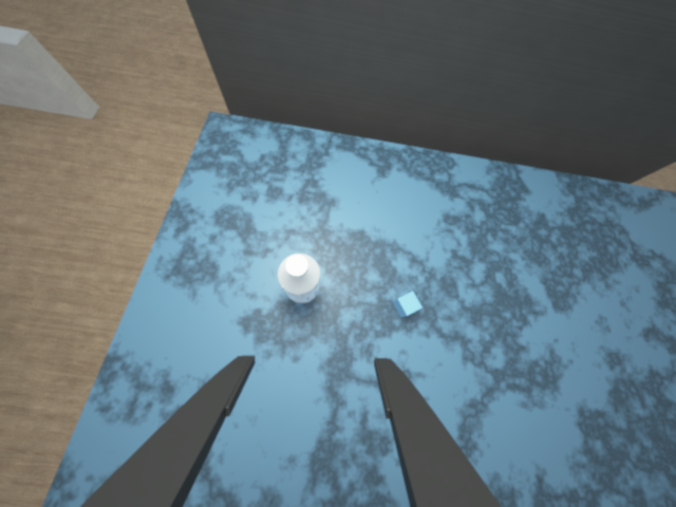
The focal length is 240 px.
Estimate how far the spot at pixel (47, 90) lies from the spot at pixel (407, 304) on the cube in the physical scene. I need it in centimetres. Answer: 187.7cm
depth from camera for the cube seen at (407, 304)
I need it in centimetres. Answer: 45.1cm
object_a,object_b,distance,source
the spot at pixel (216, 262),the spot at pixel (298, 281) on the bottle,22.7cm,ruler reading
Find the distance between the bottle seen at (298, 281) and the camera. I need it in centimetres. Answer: 35.2cm
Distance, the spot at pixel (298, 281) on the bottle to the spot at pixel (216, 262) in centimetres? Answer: 22.7cm
